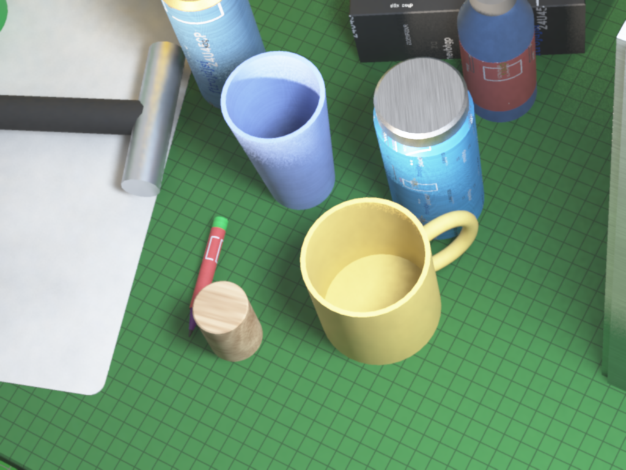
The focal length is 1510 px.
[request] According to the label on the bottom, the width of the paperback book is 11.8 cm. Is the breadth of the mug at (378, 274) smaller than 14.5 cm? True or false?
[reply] True
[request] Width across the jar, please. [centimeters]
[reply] 5.9 cm
